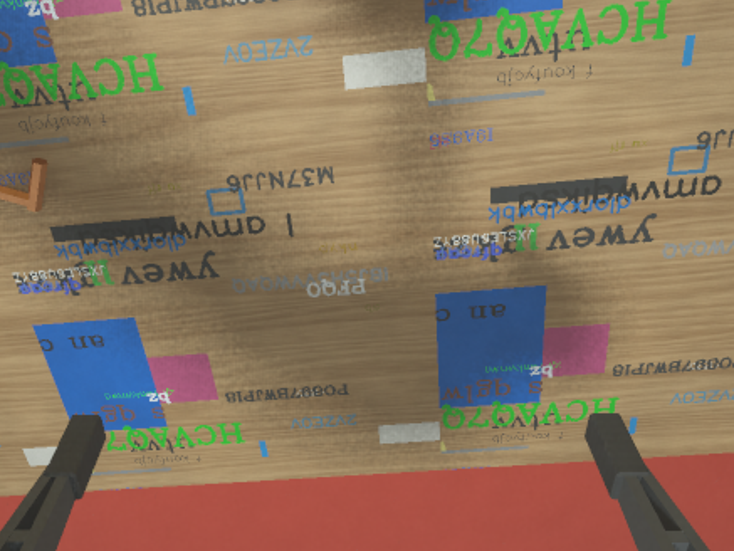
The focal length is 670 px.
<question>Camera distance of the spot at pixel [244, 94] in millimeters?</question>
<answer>approx. 274 millimetres</answer>
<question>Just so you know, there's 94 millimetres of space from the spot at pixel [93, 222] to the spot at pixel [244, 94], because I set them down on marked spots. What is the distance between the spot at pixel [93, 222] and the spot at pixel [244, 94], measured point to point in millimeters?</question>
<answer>94 millimetres</answer>
